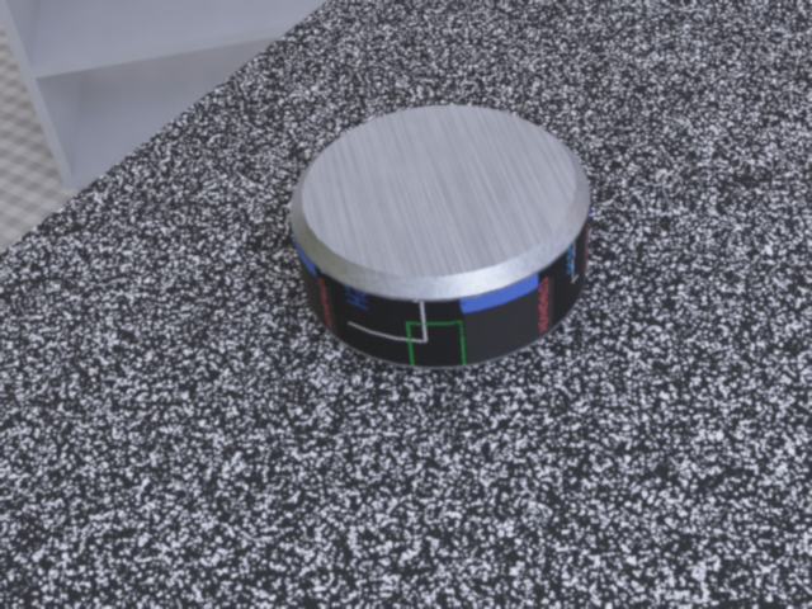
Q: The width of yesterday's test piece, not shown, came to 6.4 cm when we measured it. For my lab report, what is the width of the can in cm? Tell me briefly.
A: Roughly 8.1 centimeters.
